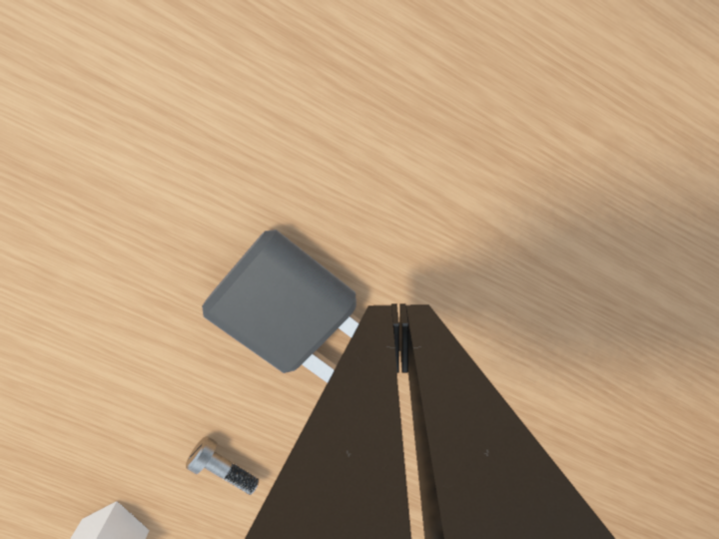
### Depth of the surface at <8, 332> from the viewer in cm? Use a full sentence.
The surface at <8, 332> sits 21 cm from the camera.

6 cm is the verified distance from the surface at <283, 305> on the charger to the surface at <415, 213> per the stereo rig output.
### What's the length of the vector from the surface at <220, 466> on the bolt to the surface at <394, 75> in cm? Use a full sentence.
Measured in 3D, the distance from the surface at <220, 466> on the bolt to the surface at <394, 75> is 18 cm.

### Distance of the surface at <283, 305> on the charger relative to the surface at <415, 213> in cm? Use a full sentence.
In the real scene, the surface at <283, 305> on the charger and the surface at <415, 213> are separated by 6 cm, point to point.

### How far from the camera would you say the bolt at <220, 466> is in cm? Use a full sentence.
The bolt at <220, 466> has a depth from the camera of 23 cm.

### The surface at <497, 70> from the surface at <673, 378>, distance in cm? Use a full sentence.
Going straight from the surface at <497, 70> to the surface at <673, 378> covers 15 cm.

